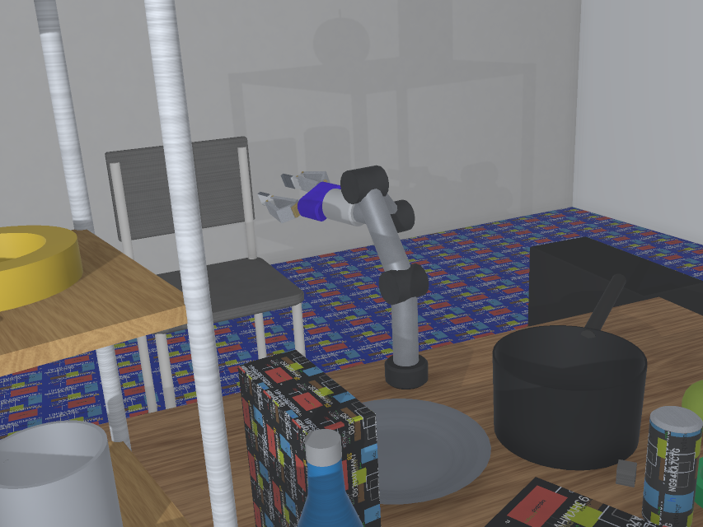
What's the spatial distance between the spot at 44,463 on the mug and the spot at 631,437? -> 722 millimetres
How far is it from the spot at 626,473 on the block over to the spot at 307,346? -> 2001 millimetres
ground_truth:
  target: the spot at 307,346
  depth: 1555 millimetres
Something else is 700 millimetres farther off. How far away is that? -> 2255 millimetres
